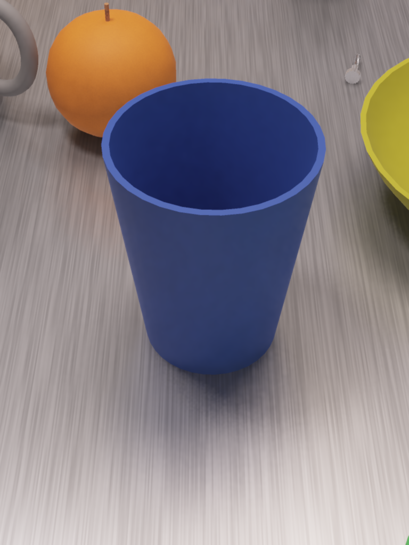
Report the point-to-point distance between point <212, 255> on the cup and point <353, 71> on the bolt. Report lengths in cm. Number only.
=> 27.6
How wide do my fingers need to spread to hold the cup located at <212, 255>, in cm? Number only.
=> 8.1
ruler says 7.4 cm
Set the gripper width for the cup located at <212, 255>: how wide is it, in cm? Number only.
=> 7.4
